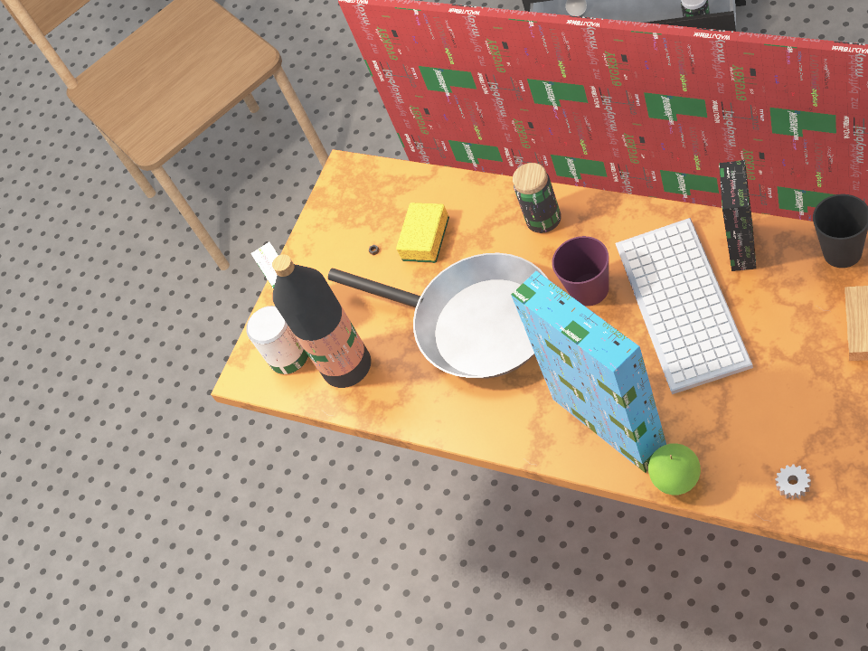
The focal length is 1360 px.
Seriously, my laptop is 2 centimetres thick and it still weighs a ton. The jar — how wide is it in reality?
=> 6 centimetres
